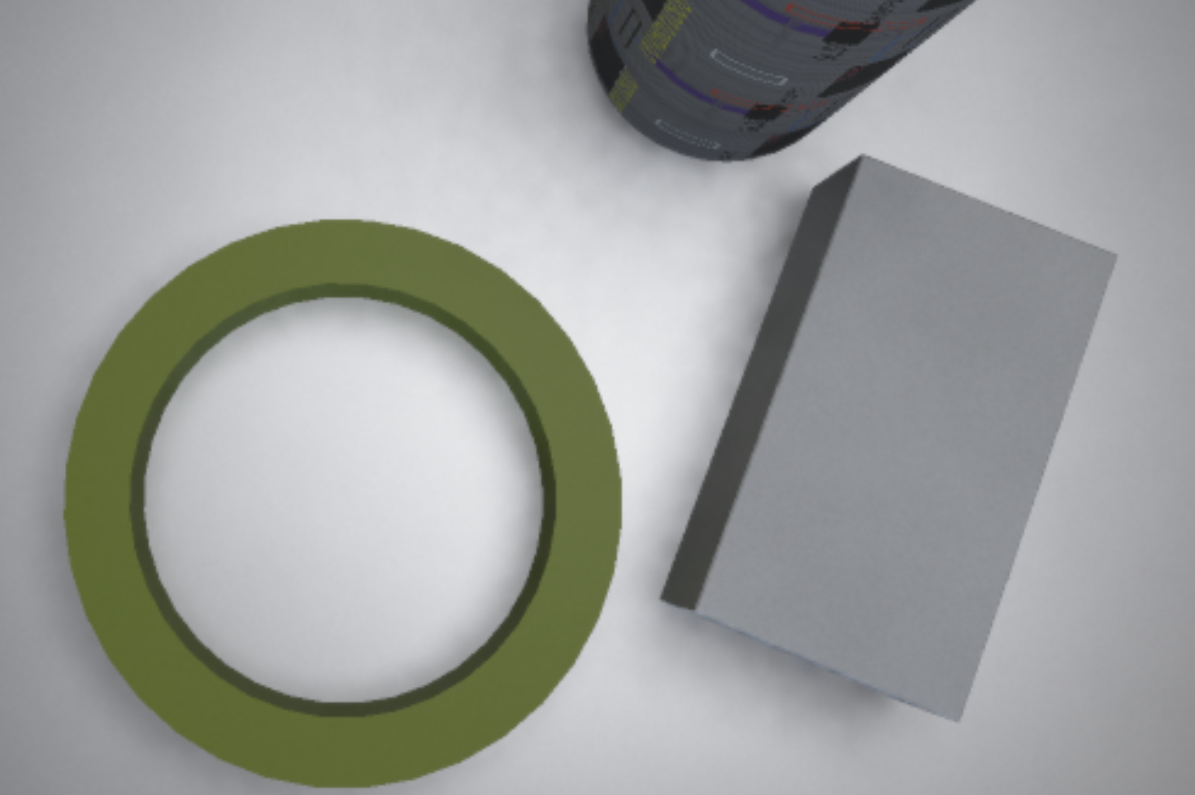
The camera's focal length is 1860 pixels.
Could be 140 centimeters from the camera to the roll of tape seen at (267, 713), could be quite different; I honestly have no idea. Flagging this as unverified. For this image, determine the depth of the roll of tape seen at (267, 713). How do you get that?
Real span ≈ 9.9 cm
Endpoints: (64, 503), (620, 503)
Span in pixels = 620 − 64 = 556 px
Distance = focal length × real span ÷ span in pixels = 1860 × 9.9 ÷ 556 = 33.1 cm
